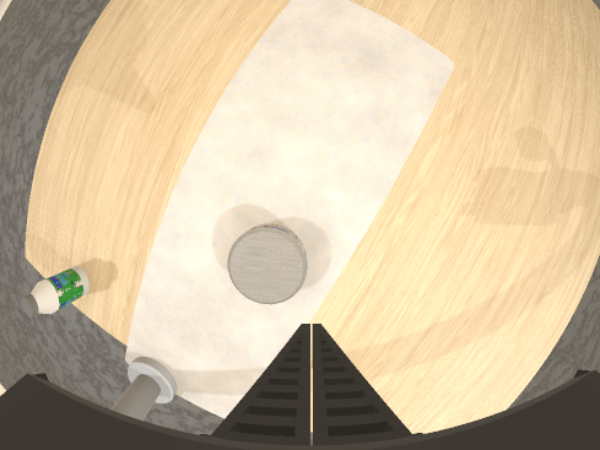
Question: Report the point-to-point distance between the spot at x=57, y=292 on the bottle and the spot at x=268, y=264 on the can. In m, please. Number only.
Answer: 0.314

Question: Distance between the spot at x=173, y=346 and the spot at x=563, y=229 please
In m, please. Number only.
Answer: 0.657

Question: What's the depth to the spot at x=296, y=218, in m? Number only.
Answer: 0.29

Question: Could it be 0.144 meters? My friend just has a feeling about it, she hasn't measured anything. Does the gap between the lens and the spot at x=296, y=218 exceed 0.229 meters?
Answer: yes

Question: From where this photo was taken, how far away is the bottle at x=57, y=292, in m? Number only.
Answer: 0.243

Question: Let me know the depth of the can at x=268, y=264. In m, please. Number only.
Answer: 0.262

